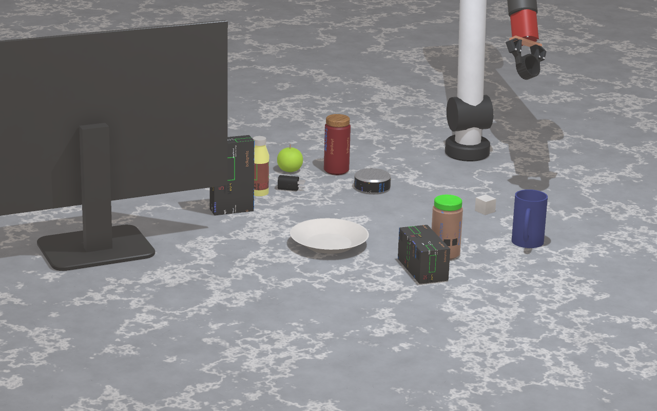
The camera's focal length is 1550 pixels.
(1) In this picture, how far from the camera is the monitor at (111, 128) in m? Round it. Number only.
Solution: 3.2
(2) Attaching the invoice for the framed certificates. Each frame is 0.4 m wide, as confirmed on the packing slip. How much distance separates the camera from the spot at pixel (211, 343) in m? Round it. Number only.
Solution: 2.9
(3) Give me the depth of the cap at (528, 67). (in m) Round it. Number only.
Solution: 3.4
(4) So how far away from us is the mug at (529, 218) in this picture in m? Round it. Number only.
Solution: 3.3
